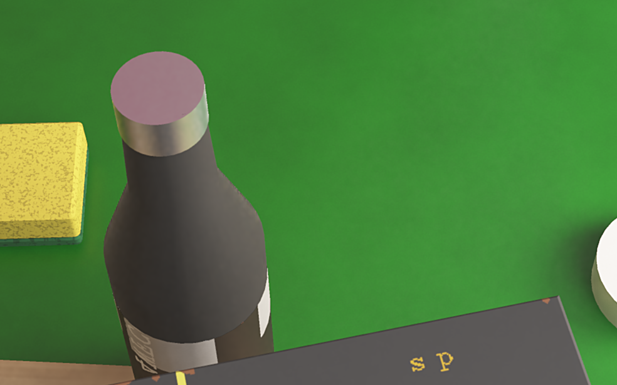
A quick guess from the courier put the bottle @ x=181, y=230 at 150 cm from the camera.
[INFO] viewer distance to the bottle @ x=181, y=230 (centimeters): 50.9
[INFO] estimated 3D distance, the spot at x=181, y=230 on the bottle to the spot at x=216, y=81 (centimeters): 27
